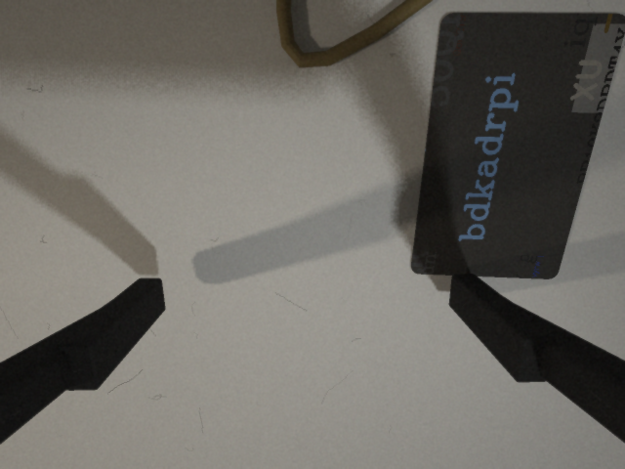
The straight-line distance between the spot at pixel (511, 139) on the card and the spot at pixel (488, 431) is 0.128 m.
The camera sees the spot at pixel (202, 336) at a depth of 0.145 m.
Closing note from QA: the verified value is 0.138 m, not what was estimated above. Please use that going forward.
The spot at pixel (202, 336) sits 0.138 m from the camera.
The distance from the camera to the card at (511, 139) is 0.107 m.
